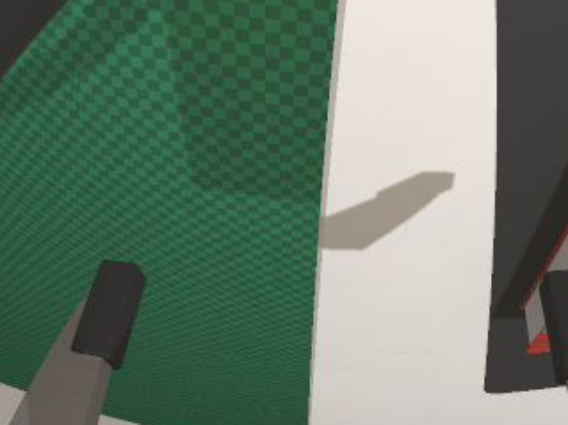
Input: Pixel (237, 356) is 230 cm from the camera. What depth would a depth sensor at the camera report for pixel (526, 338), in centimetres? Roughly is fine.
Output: 22 cm
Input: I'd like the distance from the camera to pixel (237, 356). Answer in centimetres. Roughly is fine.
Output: 230 cm
